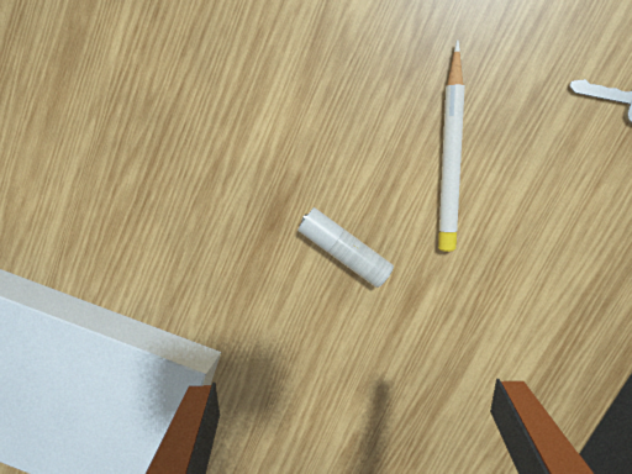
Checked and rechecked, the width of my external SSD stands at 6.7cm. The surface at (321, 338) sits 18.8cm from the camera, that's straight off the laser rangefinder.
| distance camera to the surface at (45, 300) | 18.4cm |
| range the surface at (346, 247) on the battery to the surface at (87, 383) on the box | 11.4cm |
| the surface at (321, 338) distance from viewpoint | 18.8cm |
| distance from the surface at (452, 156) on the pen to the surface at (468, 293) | 5.4cm |
